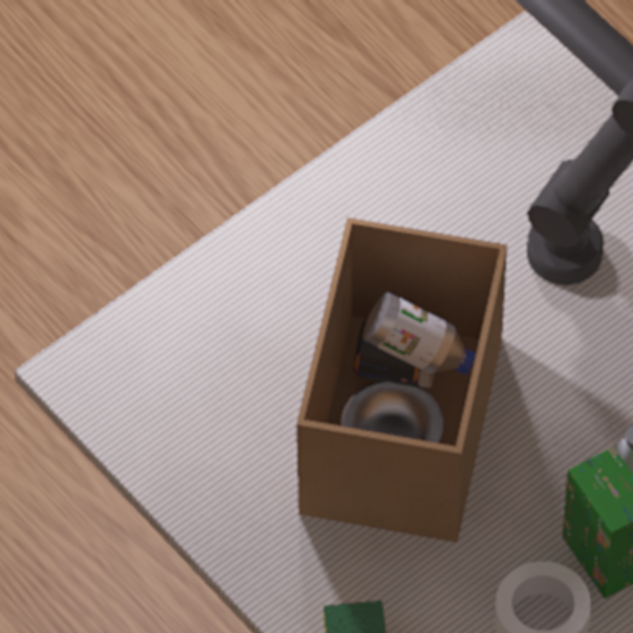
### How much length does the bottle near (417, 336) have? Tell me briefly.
Around 0.14 metres long.

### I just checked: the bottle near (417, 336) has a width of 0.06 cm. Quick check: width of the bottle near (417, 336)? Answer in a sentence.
It looks closer to 0.06 metres, so I'd double-check that 0.06 cm.

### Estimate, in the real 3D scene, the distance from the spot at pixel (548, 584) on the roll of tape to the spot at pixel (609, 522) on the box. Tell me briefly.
roughly 0.16 metres

